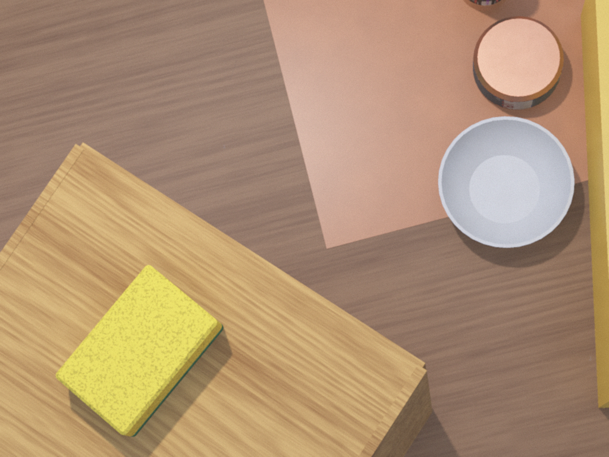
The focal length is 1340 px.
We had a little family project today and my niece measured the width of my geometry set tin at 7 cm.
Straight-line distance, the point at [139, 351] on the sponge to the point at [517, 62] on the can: 57 cm.
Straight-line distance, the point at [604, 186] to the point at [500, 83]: 17 cm.
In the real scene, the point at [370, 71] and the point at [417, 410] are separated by 42.1 cm, point to point.
